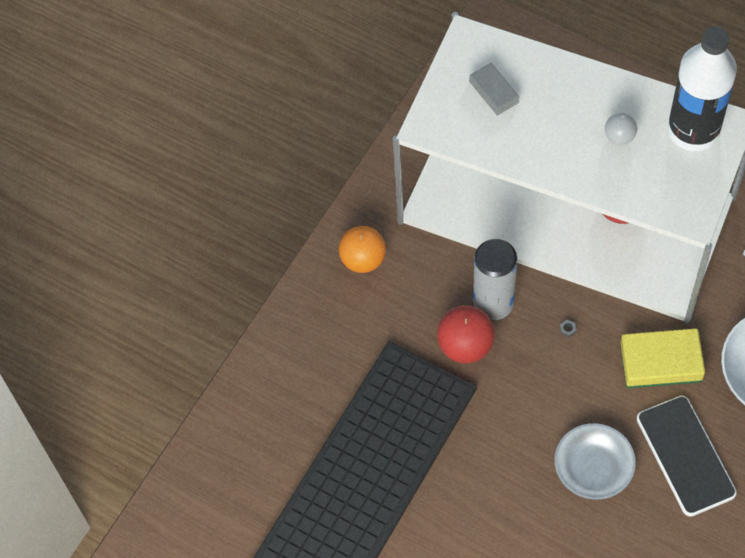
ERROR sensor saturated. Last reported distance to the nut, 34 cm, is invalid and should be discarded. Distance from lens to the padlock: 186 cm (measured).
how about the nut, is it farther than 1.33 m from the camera Yes
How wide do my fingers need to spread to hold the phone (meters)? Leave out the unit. 0.07
